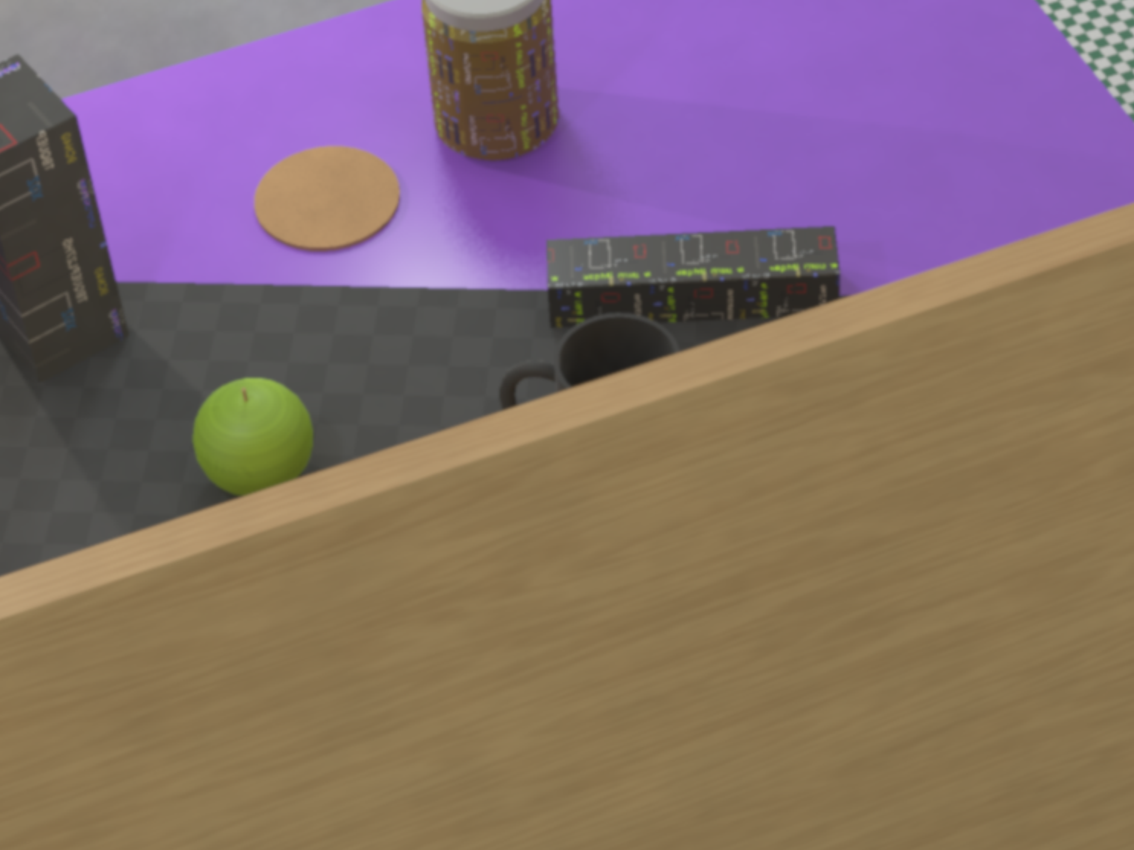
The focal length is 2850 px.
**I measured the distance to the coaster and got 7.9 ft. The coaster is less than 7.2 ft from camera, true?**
No.

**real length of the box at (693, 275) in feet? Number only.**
0.8

